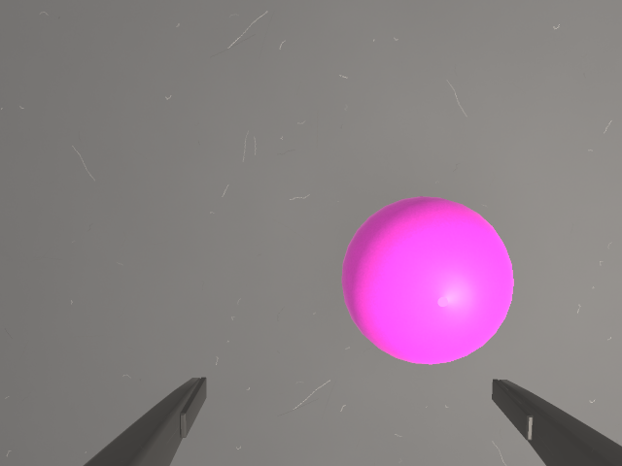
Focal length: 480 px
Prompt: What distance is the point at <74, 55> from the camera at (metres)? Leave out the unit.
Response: 0.222

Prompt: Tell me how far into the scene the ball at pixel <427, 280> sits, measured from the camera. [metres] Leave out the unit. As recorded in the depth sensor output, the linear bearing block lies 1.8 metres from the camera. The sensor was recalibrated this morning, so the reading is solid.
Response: 0.163

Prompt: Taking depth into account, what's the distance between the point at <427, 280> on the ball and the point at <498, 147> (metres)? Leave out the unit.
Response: 0.091

